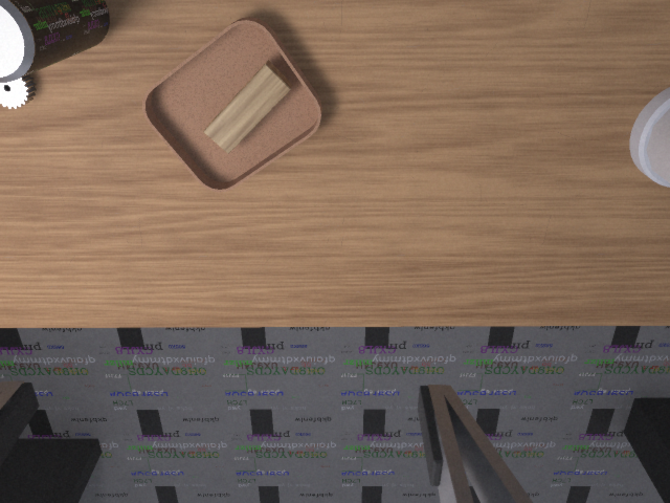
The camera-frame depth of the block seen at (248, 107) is 0.46 m.
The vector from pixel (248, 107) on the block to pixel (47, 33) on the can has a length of 0.16 m.
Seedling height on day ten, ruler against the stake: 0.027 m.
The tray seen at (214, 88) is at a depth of 0.47 m.
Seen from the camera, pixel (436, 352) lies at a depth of 1.75 m.
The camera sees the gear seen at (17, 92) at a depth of 0.46 m.
